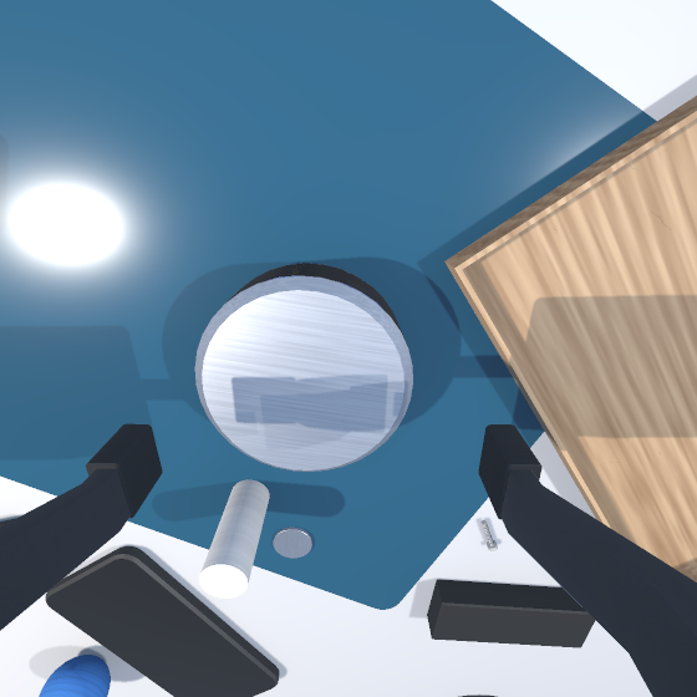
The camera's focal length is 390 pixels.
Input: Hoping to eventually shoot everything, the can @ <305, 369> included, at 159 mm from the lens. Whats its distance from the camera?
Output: ~144 mm
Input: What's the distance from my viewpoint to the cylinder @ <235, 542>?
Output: ~171 mm
